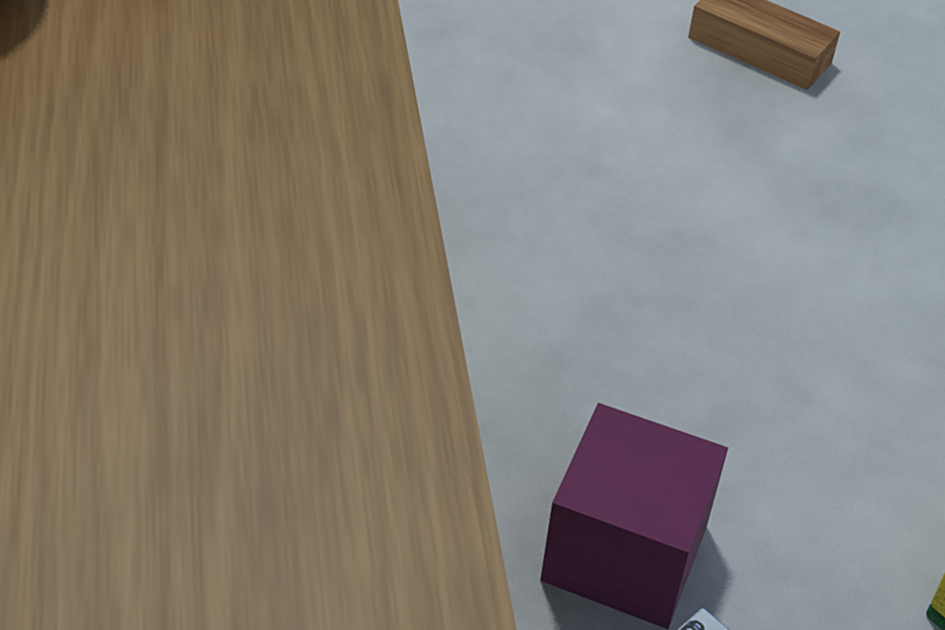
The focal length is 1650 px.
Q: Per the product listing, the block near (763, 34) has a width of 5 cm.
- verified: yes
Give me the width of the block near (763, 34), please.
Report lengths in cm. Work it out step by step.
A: Actual span ≈ 5.0 cm (as stated)
No estimate is needed, so the answer is 5.0 cm.
